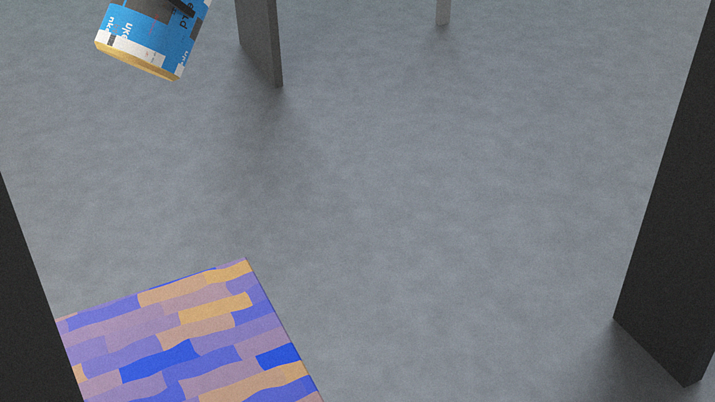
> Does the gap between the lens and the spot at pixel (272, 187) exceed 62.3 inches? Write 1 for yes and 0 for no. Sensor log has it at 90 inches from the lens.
1
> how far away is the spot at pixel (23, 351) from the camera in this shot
Roughly 12.9 inches
